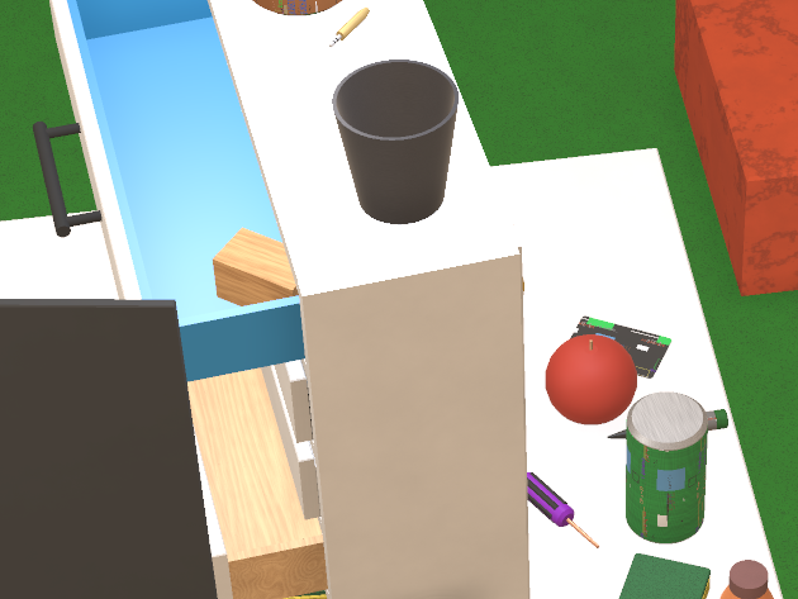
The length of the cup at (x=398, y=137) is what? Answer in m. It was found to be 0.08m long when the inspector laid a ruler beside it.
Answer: 0.08m end to end.
